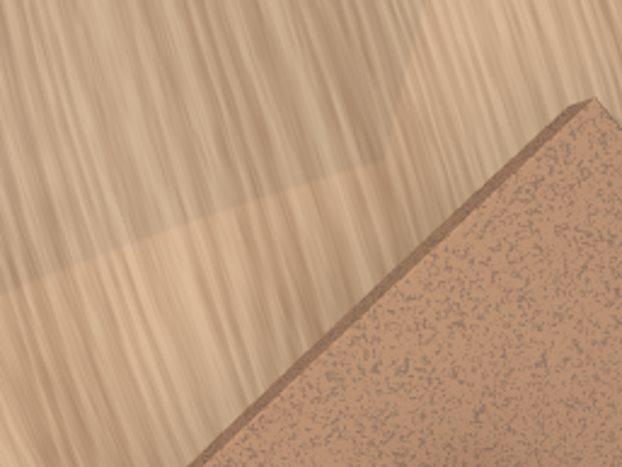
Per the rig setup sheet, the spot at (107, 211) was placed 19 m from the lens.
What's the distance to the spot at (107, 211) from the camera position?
Roughly 19 cm. The 19 m figure must have the wrong number or unit.

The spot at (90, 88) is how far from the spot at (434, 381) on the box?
13.5 cm

